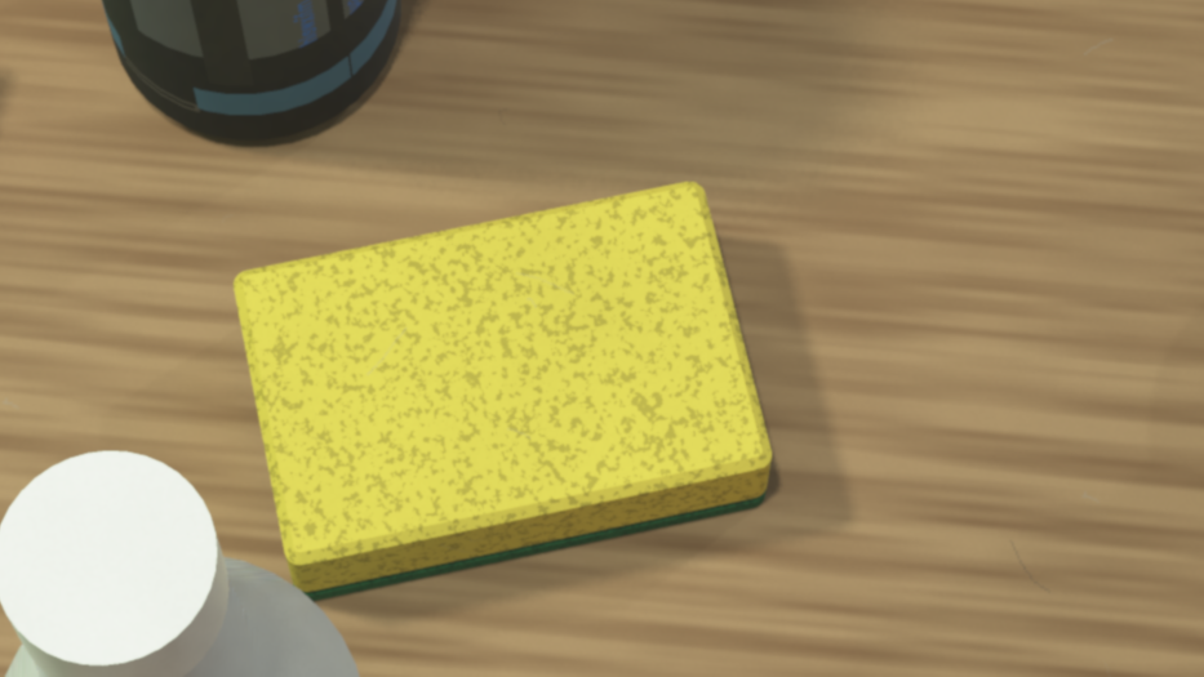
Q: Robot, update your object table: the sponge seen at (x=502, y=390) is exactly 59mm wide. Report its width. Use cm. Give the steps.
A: Actual size ≈ 5.9 cm (from the question)
So the width is 5.9 cm.
